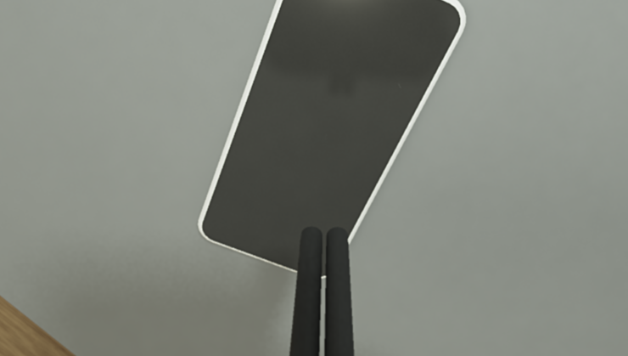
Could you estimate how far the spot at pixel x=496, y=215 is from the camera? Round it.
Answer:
0.25 meters
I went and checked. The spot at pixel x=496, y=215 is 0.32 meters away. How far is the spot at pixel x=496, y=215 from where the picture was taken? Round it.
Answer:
0.32 meters
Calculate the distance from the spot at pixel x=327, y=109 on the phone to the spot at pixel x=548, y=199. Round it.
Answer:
0.14 meters
